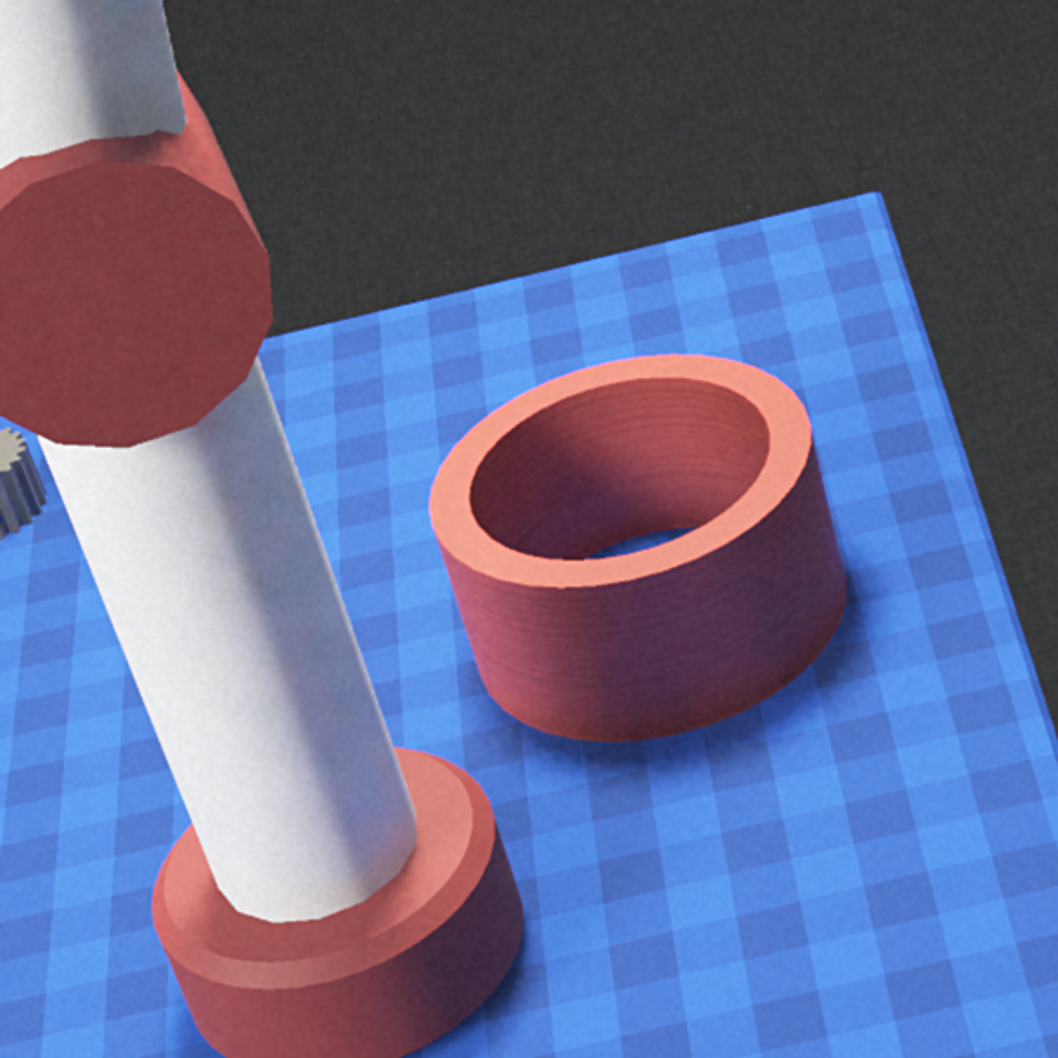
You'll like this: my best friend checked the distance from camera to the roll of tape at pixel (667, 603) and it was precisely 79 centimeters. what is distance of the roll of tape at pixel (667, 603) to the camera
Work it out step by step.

Distance ≈ 79.0 cm (from the question)
No estimate is needed, so the answer is 79.0 cm.
